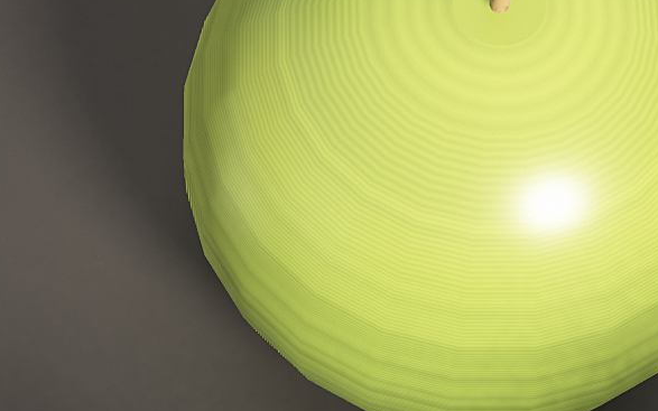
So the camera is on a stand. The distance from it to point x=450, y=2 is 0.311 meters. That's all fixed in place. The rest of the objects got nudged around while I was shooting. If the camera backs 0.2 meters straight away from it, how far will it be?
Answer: That would be 0.511 meters.
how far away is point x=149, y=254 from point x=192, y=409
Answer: It comes to 0.026 meters.
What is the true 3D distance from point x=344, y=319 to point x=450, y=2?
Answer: 0.043 meters
